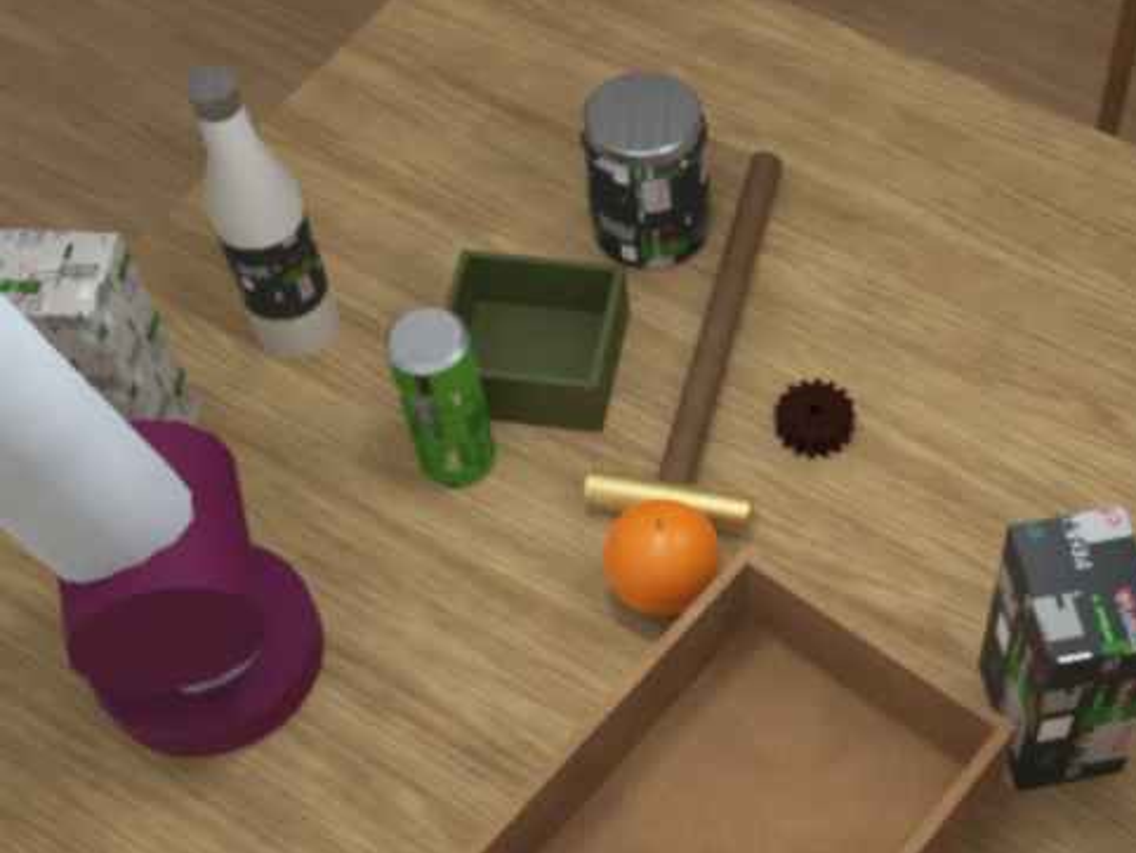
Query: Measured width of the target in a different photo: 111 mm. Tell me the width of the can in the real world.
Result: around 49 mm
